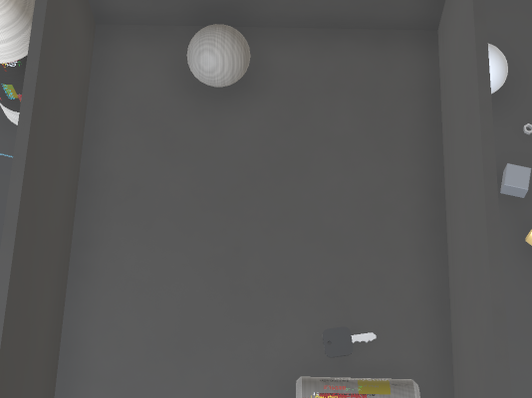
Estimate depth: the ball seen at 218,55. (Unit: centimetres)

112.4 cm

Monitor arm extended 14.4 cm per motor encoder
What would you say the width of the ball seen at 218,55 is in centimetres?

6.4 cm

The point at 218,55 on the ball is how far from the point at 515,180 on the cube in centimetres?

32.7 cm

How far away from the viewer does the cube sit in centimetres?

110.4 cm

